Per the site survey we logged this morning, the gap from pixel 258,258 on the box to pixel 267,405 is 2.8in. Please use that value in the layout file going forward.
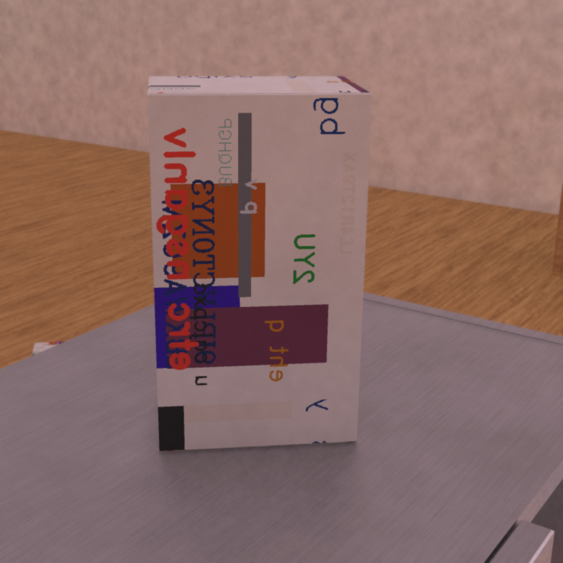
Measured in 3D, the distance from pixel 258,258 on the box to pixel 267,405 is 2.8in.
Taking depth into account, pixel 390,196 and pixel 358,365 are 127.5in apart.
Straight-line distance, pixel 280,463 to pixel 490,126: 125.7in.
